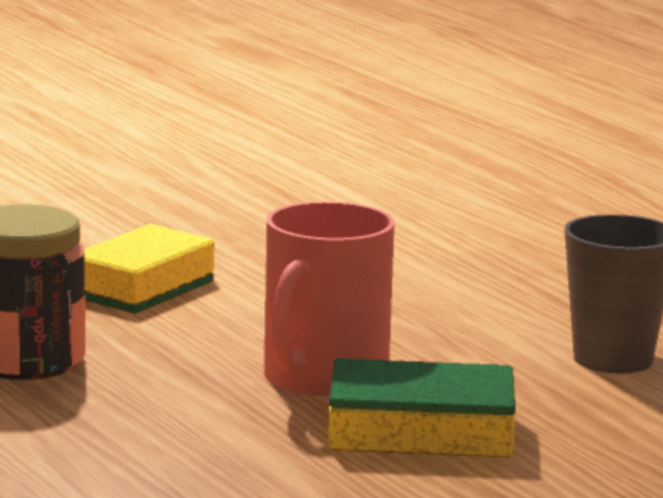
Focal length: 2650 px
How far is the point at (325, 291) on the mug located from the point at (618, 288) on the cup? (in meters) 0.19 m
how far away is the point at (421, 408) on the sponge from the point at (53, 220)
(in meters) 0.28 m
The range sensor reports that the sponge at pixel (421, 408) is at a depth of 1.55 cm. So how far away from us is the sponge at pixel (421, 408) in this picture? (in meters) That 1.55 cm doesn't fit this picture. I'd estimate 1.55 m.
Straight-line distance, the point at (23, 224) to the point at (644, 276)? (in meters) 0.39 m
